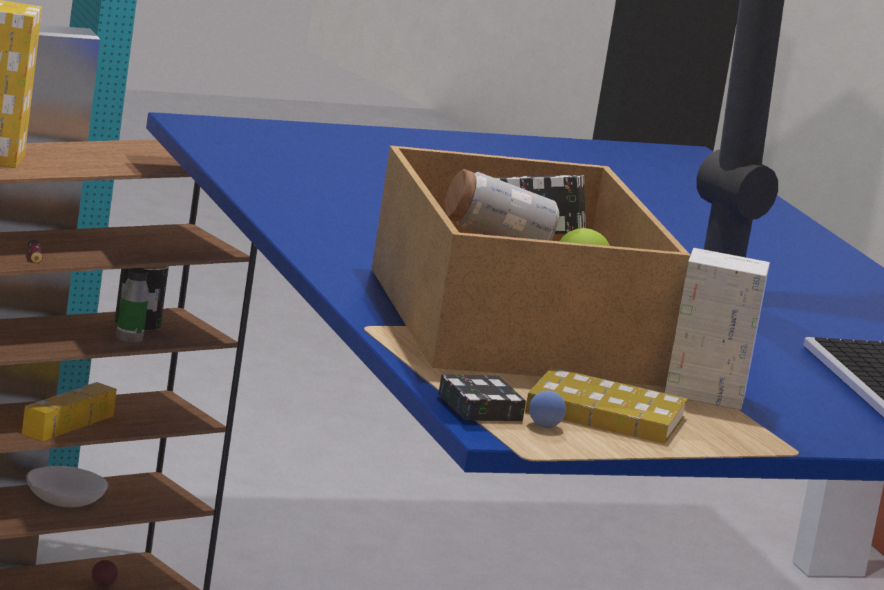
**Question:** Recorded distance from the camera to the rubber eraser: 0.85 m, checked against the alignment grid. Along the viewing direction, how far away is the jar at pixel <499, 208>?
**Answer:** approximately 4.01 m

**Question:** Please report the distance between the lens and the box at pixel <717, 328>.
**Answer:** approximately 3.89 m

